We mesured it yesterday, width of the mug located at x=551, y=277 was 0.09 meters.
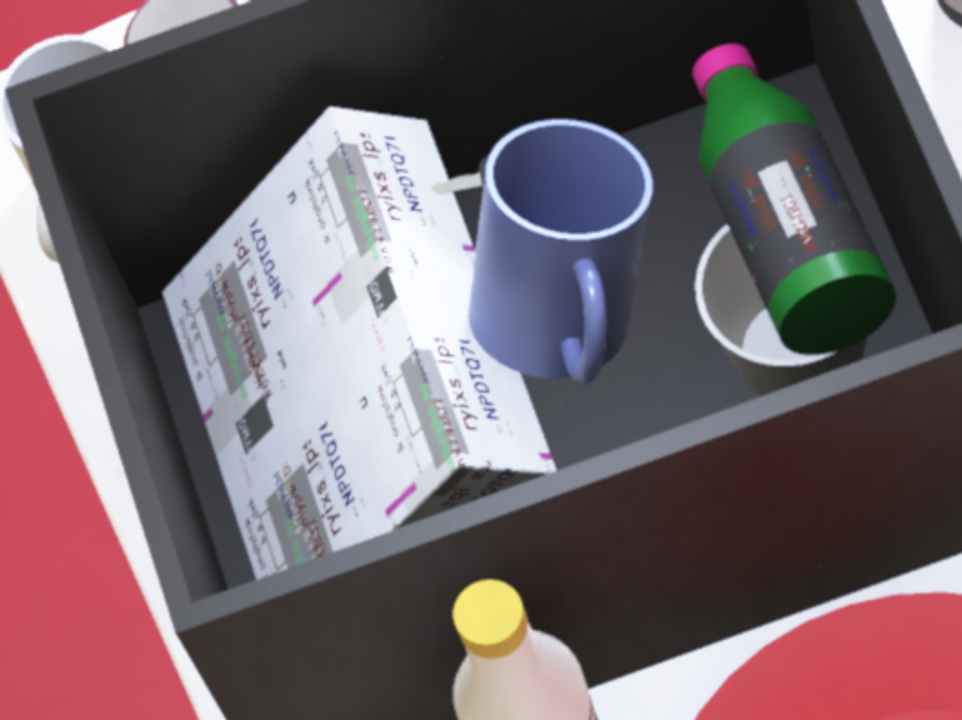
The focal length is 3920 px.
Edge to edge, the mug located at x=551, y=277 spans 0.09 meters.
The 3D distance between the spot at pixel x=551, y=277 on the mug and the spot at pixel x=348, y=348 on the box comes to 0.15 meters.
